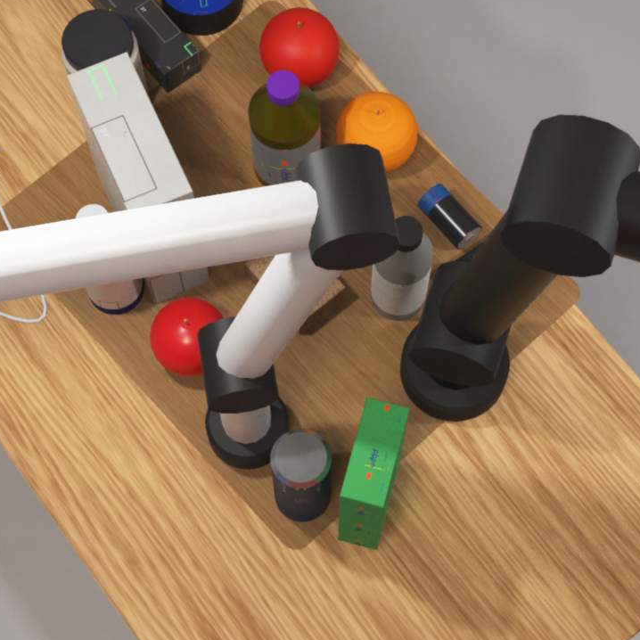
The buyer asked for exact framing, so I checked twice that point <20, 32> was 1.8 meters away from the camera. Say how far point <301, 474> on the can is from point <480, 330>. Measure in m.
Approximately 0.22 meters

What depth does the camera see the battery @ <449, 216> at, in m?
Approximately 1.67 meters

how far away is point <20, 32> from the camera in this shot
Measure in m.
1.8 meters

